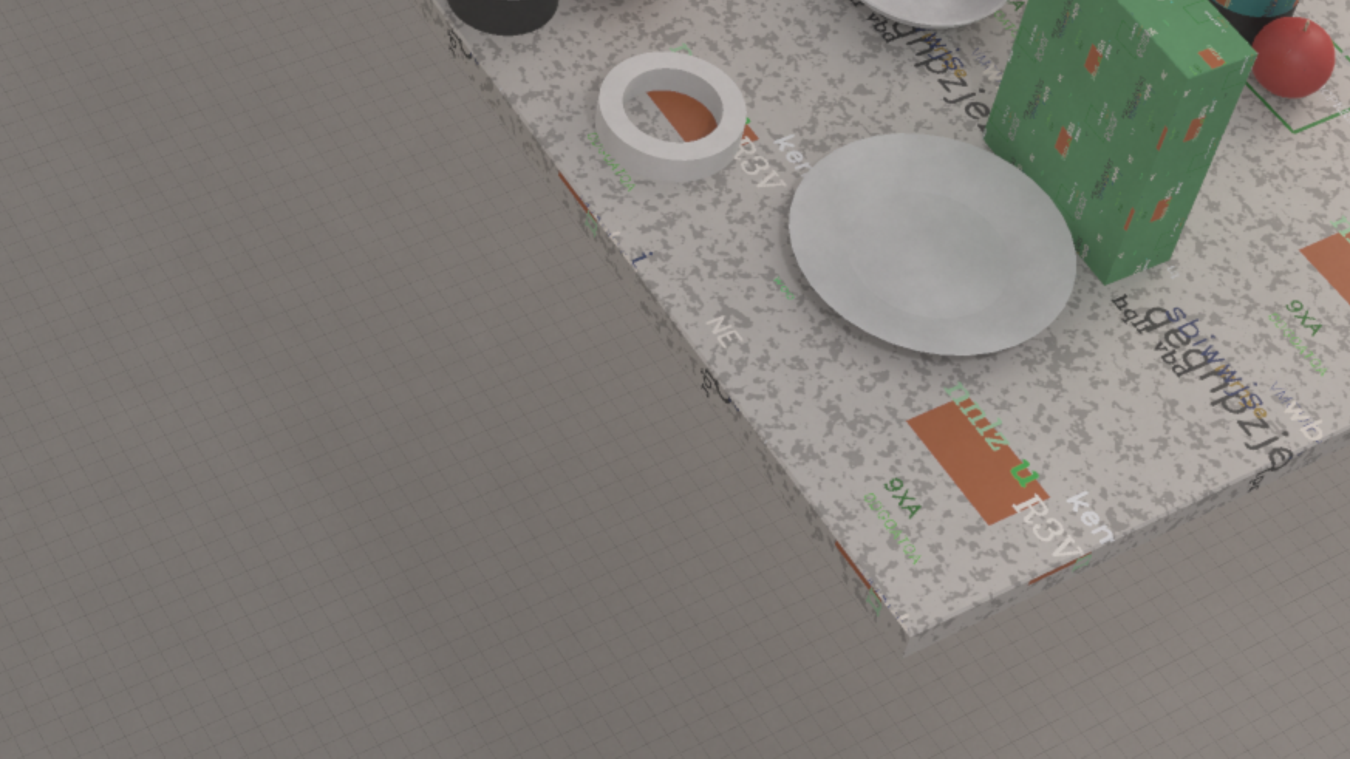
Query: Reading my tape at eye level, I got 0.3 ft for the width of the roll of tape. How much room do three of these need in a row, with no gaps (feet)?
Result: 0.9 ft
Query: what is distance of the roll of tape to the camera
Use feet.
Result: 5.8 ft
